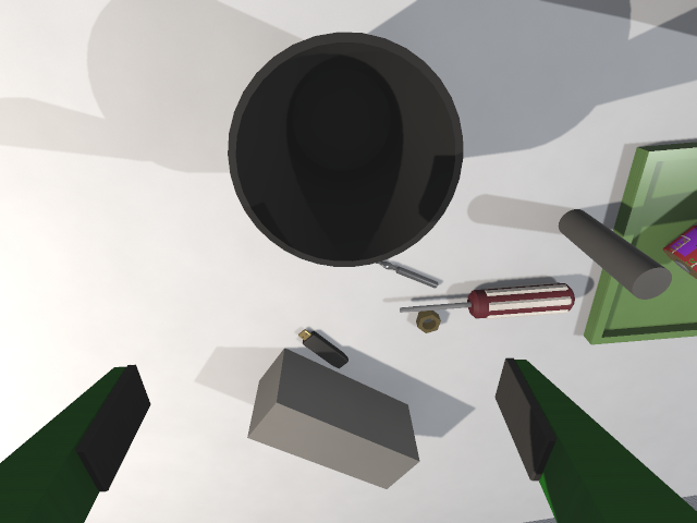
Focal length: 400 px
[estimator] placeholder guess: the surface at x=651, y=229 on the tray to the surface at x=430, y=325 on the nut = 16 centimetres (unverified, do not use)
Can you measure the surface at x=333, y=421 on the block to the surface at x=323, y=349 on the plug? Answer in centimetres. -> 5.4
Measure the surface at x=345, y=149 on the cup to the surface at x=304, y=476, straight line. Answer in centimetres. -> 33.8
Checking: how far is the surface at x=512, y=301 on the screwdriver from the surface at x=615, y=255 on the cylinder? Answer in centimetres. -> 7.6
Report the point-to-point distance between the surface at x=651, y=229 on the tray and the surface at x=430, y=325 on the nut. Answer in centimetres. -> 16.8
